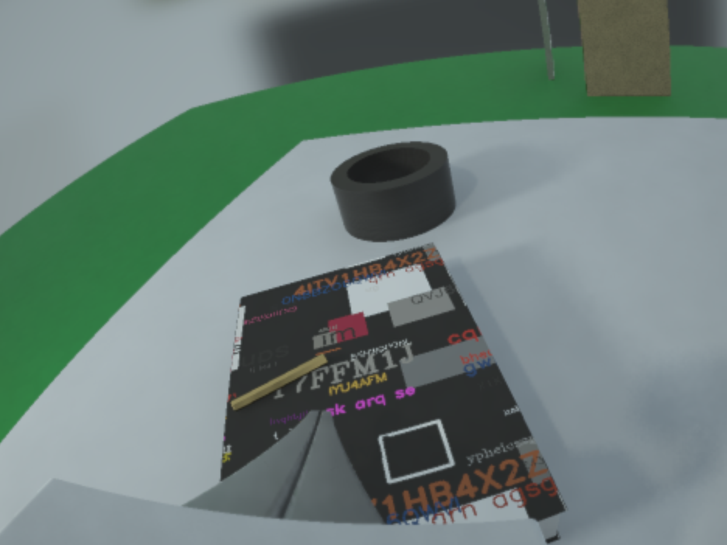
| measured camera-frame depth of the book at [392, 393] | 22 cm |
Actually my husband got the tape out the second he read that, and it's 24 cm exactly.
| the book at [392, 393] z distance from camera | 24 cm |
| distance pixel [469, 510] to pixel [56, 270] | 305 cm |
